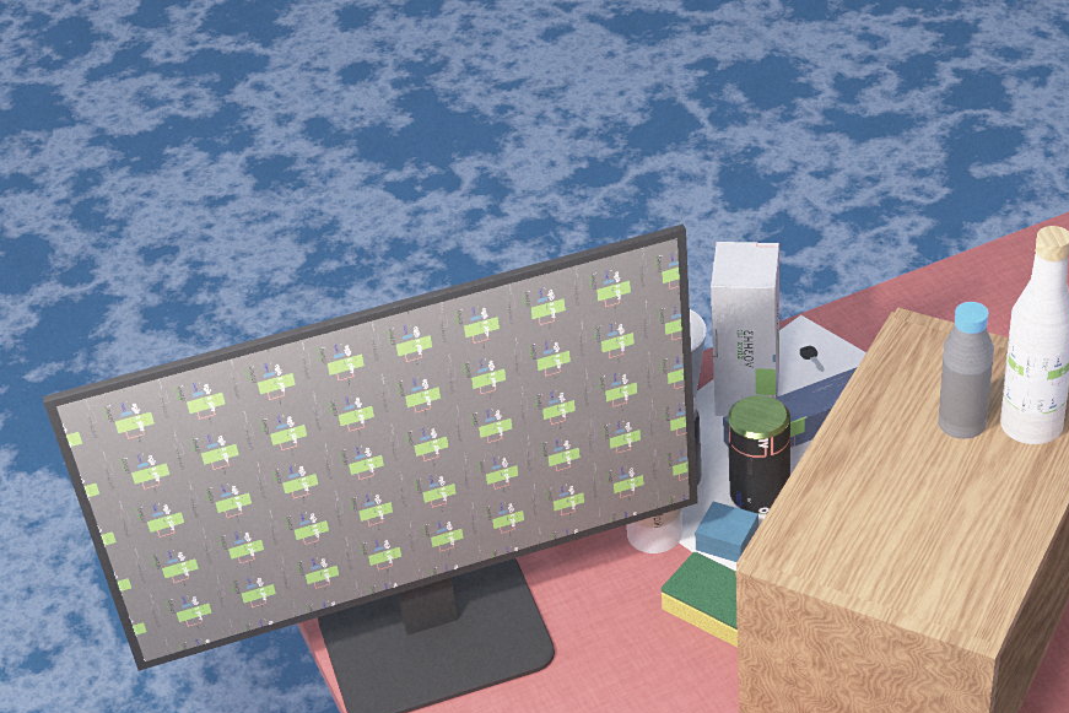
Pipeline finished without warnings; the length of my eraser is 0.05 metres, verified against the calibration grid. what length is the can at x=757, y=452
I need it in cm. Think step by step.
Depth ~ 210.2 cm
Endpoints: (759, 395), (759, 513)
Apparent span = 513 - 395 = 118 px
Focal length ~ 1960 px
True span = depth * apparent span / focal length = 210.2 * 118 / 1960 = 12.7 cm
